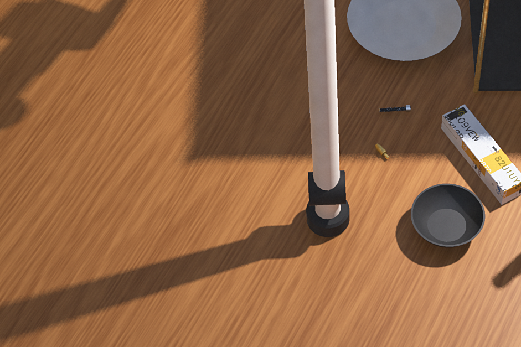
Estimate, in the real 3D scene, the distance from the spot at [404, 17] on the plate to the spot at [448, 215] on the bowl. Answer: 0.43 meters
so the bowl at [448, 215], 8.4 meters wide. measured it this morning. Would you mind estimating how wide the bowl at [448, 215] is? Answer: Roughly 0.12 meters. The 8.4 meters figure must have the wrong number or unit.
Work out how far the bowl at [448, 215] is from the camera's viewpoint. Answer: 2 meters
